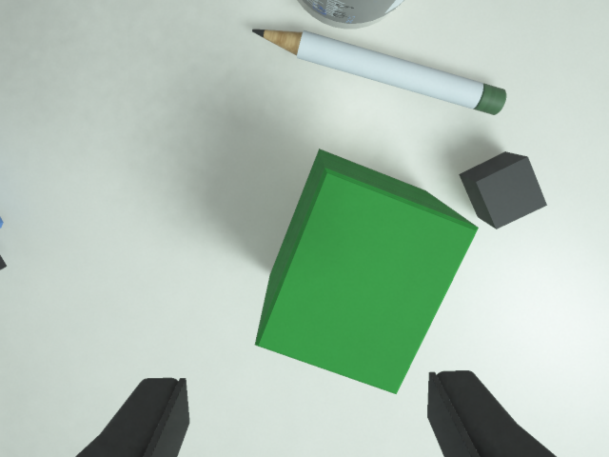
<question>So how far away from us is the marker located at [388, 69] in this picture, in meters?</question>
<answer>0.208 meters</answer>
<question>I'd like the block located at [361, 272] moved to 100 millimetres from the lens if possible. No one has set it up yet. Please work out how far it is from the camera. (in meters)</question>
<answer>0.164 meters</answer>
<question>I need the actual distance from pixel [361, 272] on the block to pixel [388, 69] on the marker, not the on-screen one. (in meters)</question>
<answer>0.097 meters</answer>
